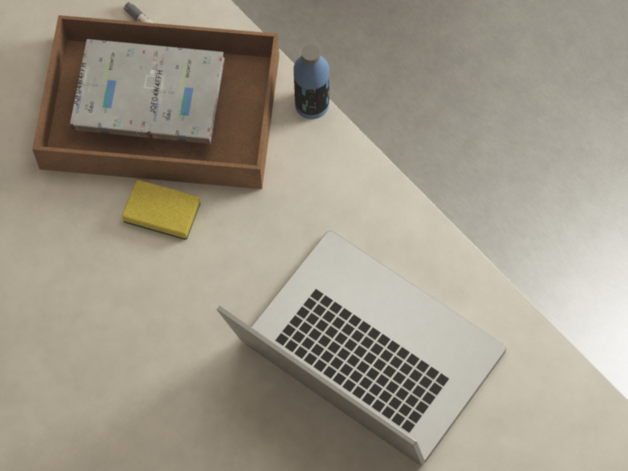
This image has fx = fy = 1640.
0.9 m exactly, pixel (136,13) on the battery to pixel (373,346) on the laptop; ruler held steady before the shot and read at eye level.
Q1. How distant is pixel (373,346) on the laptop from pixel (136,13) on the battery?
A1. The direct distance between pixel (136,13) on the battery and pixel (373,346) on the laptop works out to 0.9 m.

